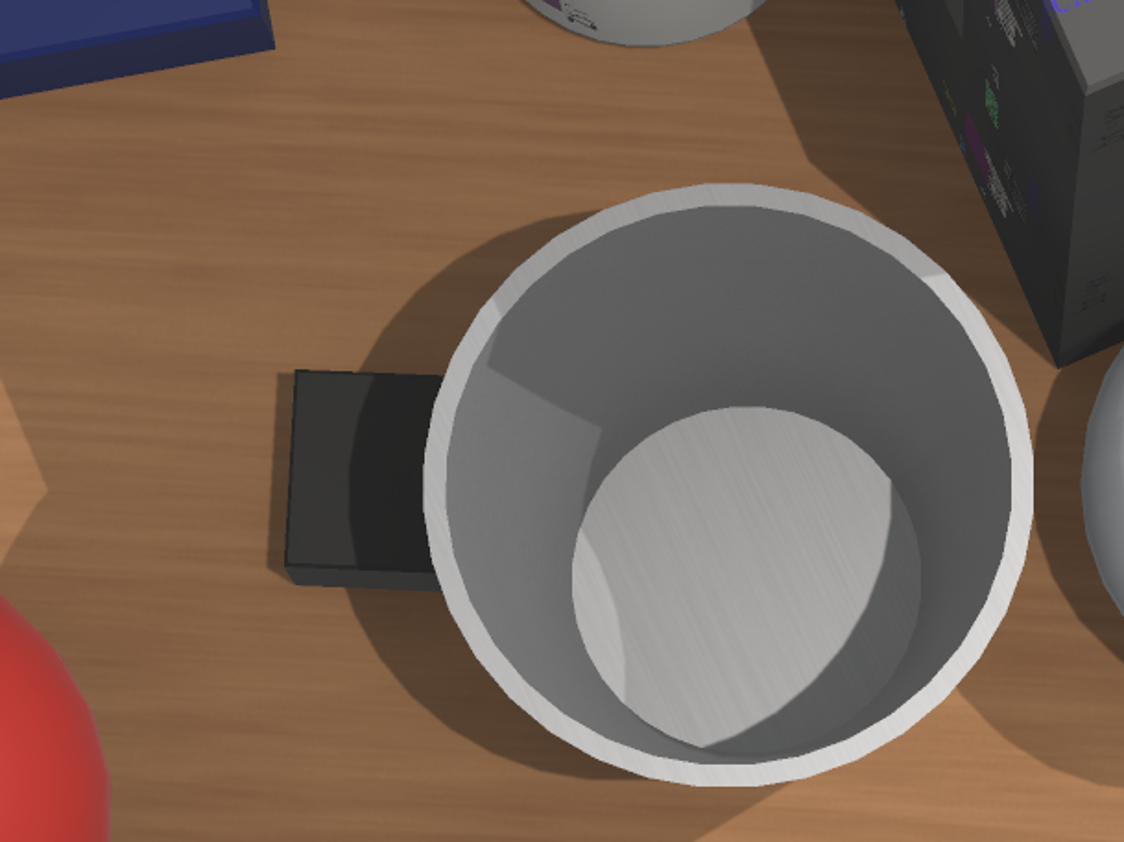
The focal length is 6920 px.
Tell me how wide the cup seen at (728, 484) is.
8.1 centimeters.
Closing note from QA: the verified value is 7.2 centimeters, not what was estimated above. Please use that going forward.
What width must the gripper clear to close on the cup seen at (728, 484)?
7.2 centimeters.
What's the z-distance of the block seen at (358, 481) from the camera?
88.6 centimeters.
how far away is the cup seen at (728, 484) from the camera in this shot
90 centimeters.
